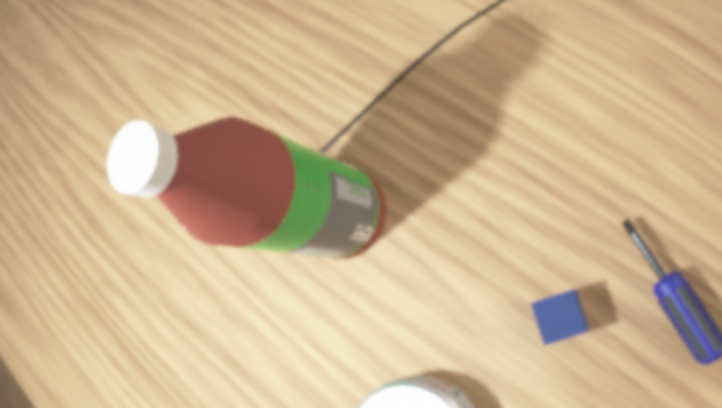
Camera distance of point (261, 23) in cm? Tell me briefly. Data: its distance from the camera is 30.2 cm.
Depth: 30.2 cm.
